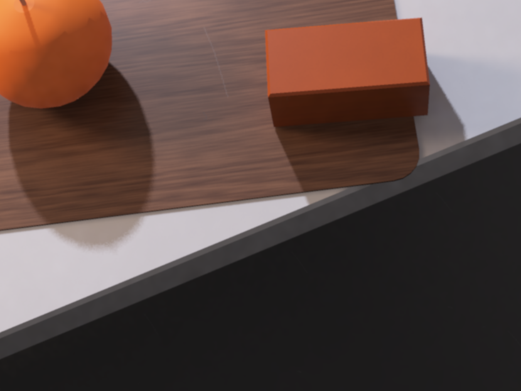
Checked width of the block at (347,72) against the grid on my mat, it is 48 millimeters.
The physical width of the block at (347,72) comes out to 48 millimeters.
